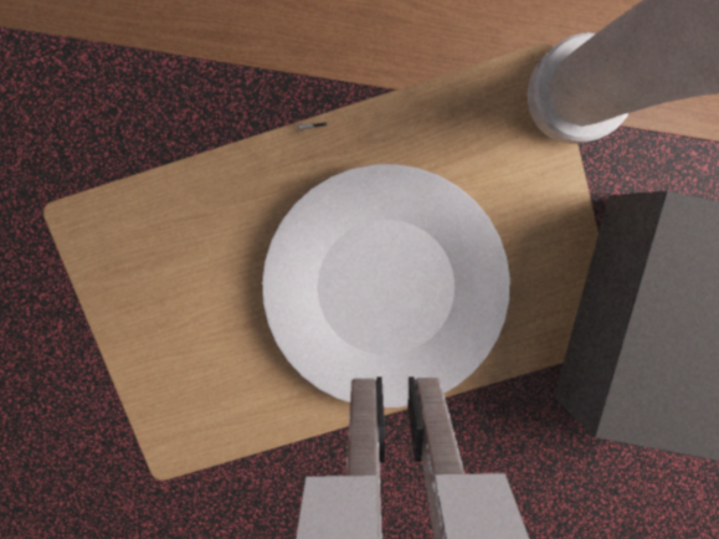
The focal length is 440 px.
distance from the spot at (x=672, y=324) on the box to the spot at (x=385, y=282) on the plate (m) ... 0.24
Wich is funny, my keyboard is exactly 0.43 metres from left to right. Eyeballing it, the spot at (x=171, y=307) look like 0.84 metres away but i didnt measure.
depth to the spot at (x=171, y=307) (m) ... 0.43
